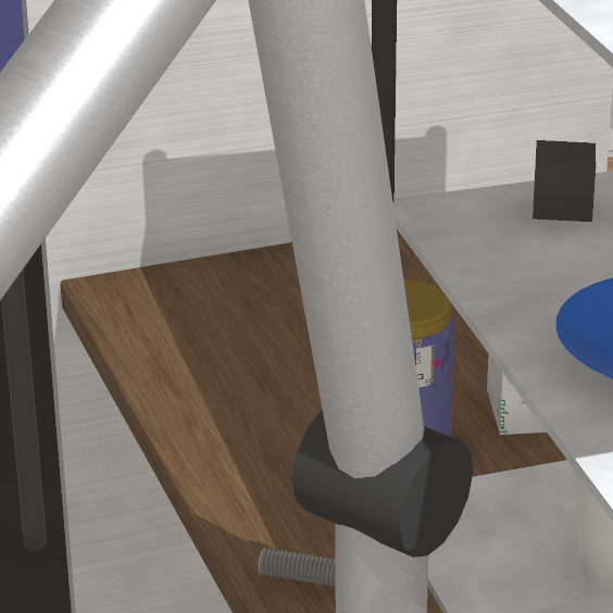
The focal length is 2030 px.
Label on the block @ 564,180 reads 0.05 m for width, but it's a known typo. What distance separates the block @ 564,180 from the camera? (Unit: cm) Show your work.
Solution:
Actual size: about 4.0 cm
Edge pixels: (535, 179), (594, 182)
Apparent size = sqrt((594 - 535)^2 + (182 - 179)^2) = 59 px
Distance from the camera = focal length * actual size / apparent size = 2030 * 4.0 / 59 = 137.6 cm
